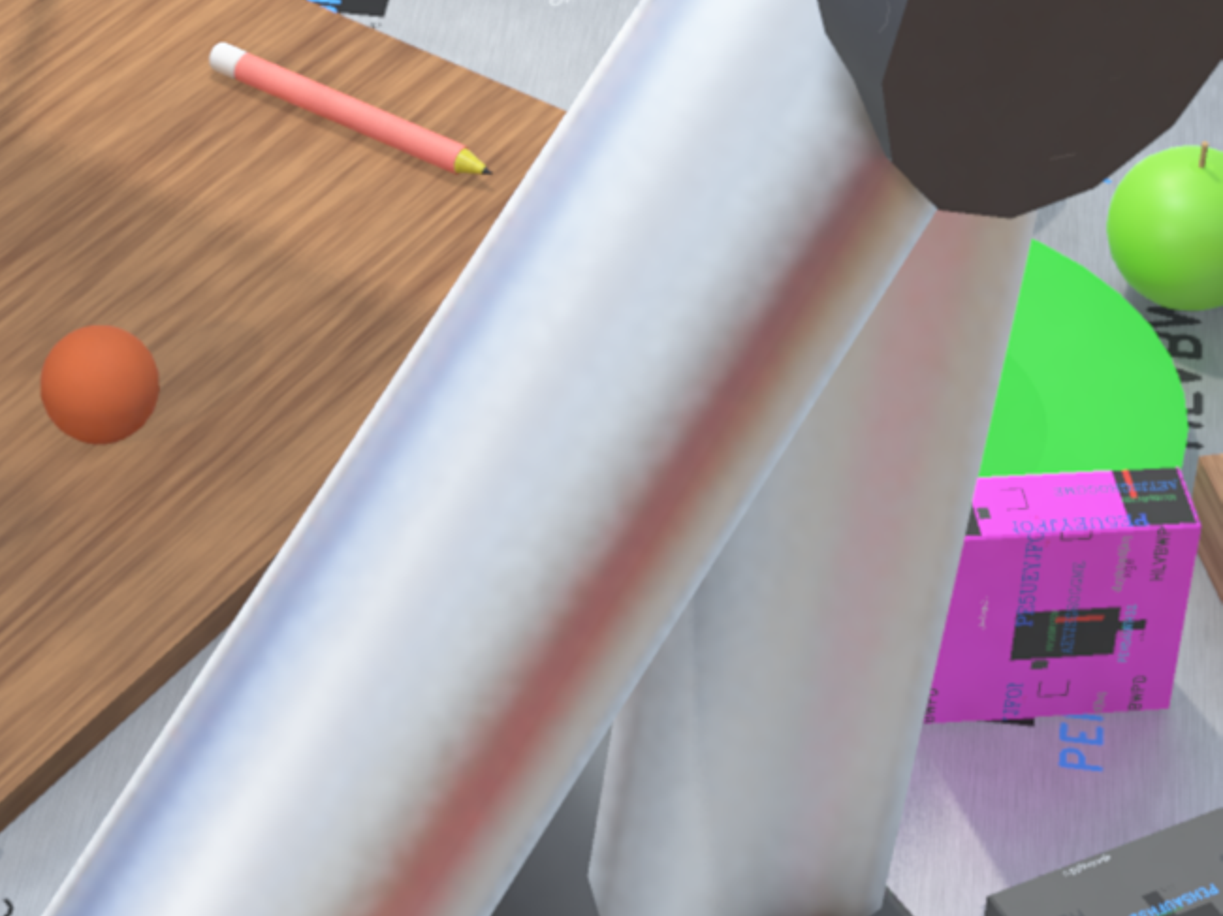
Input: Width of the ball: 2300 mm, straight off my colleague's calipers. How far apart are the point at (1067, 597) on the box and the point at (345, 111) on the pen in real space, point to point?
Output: about 370 mm
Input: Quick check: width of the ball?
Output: It looks closer to 39 mm, so I'd double-check that 2300 mm.
